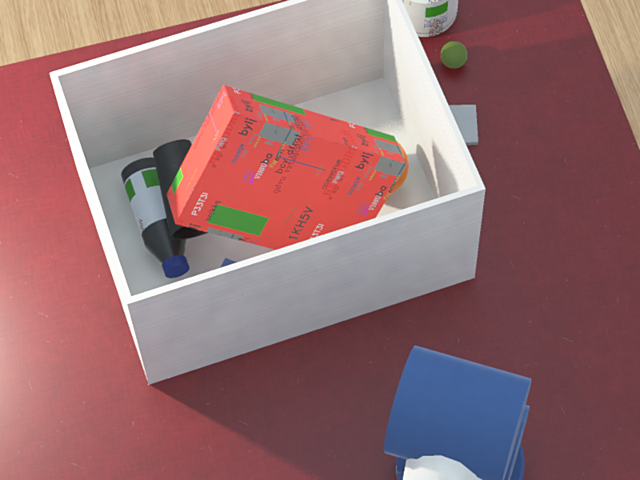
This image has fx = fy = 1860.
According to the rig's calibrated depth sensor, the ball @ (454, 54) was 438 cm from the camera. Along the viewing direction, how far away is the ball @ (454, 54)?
438 cm.
